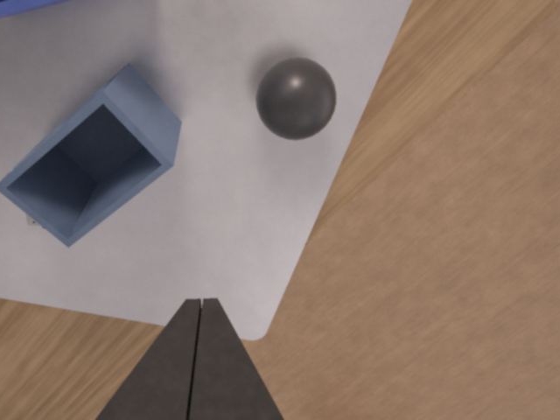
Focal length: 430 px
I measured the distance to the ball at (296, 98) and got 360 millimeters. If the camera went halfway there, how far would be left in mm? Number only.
180
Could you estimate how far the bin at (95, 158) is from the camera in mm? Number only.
428
